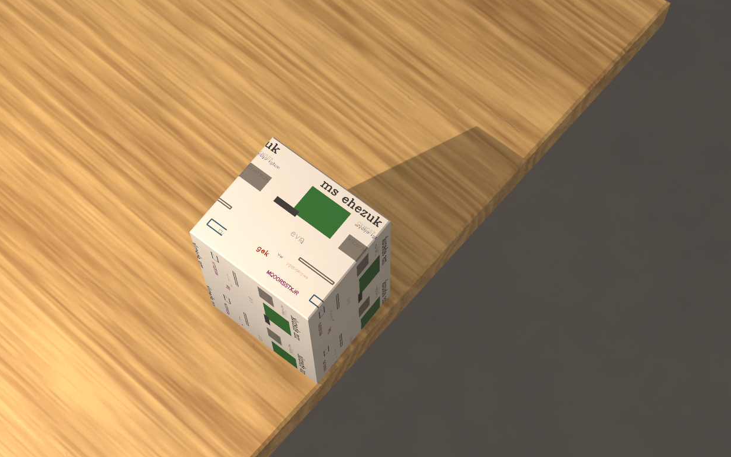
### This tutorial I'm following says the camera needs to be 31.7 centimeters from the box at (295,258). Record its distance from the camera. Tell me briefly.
The range from the camera to the box at (295,258) is 77.3 centimeters.

